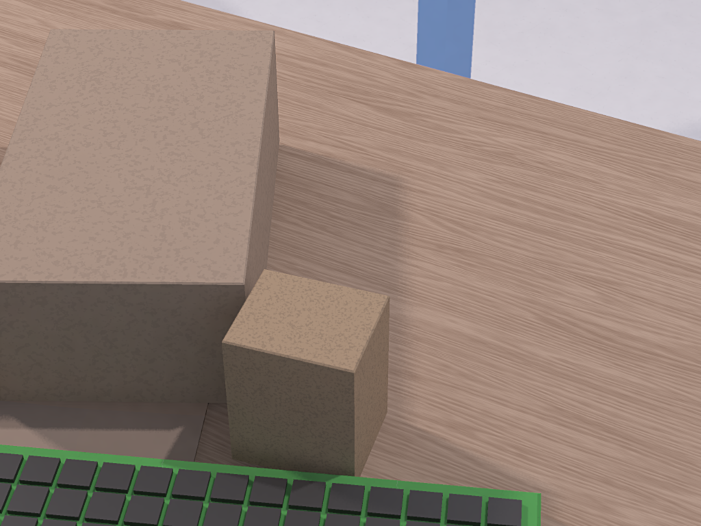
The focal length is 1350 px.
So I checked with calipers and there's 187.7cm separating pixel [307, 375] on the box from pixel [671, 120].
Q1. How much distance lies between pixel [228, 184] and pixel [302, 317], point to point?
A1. 11.1cm

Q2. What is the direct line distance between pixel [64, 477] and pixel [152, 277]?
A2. 10.7cm

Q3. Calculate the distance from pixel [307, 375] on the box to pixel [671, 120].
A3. 187.7cm

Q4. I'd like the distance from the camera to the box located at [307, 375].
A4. 63.5cm

